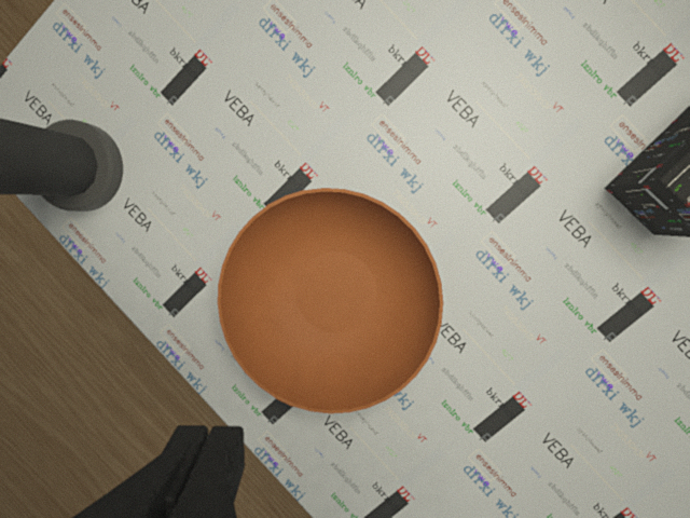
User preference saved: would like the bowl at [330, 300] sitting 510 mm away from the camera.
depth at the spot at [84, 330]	1174 mm
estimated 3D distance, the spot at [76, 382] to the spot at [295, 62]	1134 mm
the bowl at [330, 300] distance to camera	442 mm
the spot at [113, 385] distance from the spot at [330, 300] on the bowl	989 mm
